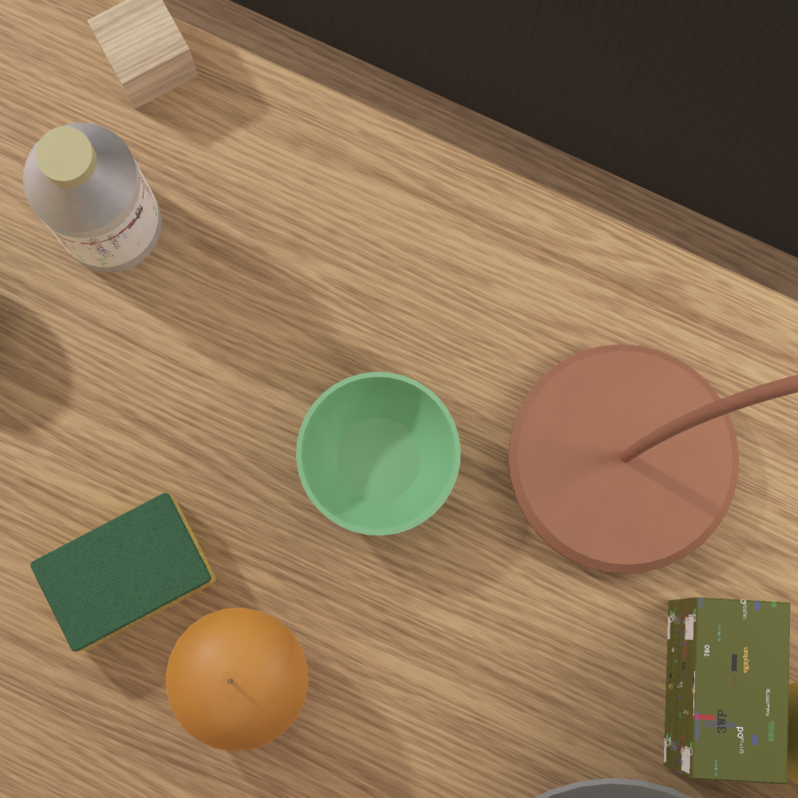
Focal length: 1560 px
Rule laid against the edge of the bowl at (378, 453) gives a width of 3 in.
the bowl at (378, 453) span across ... 3 in.
